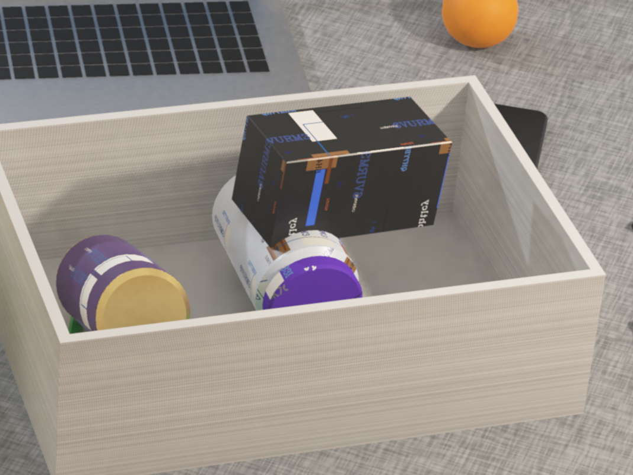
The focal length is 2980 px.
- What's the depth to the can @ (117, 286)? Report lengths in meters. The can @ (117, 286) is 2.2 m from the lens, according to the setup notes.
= 2.2
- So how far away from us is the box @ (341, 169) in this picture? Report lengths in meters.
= 2.28
